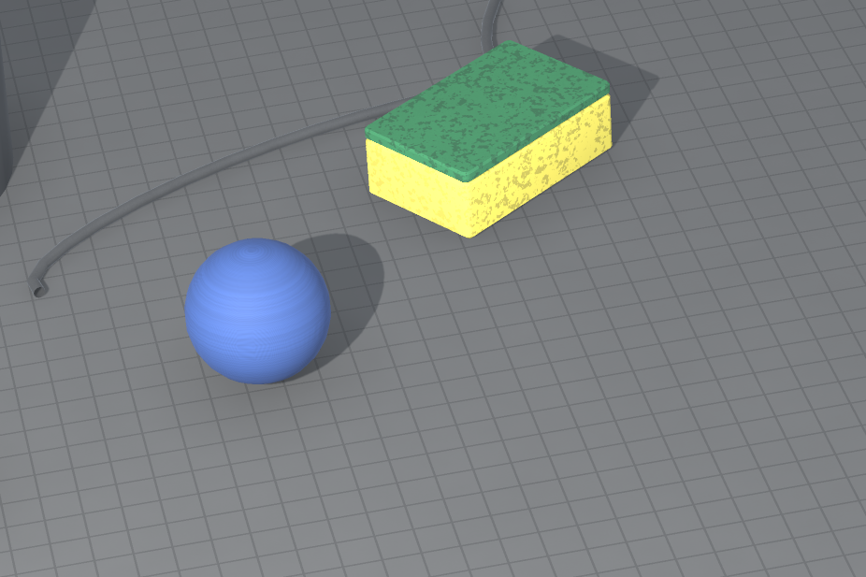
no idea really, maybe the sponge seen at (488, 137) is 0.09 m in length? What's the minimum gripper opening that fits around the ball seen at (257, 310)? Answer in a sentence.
The width across the ball seen at (257, 310) works out to 0.07 m.
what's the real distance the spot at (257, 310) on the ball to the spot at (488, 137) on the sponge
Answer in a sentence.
The distance from the spot at (257, 310) on the ball to the spot at (488, 137) on the sponge is 0.19 m.
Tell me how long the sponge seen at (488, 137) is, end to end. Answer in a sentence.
Along its longest axis, the sponge seen at (488, 137) measures 0.12 m.
